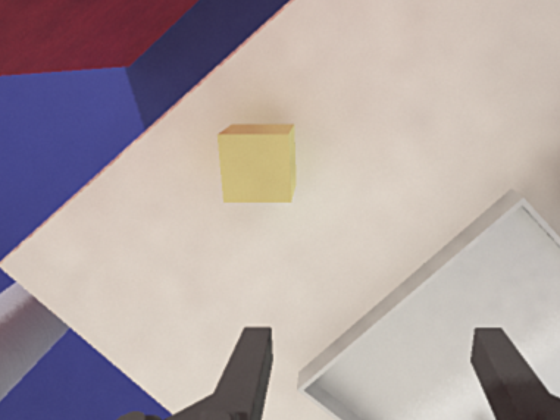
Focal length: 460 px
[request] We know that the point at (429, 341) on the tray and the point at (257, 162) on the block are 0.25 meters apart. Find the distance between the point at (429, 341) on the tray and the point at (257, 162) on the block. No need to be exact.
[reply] 0.25 meters
